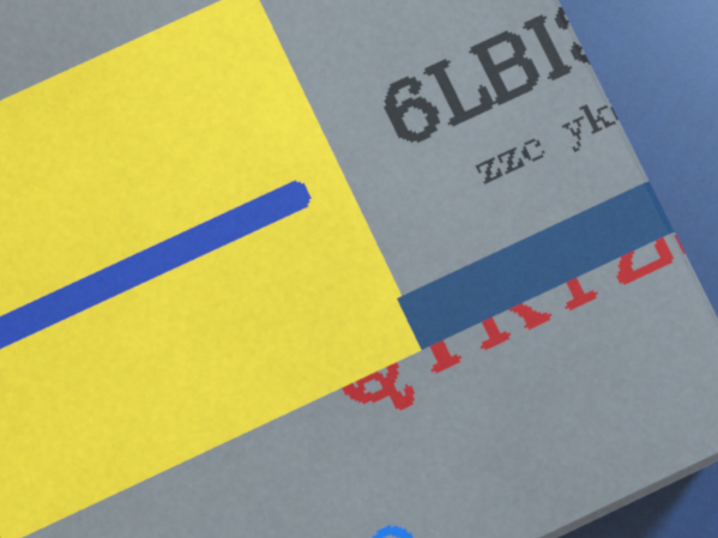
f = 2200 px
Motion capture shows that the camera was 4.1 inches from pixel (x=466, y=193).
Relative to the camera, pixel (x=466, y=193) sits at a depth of 4.1 inches.
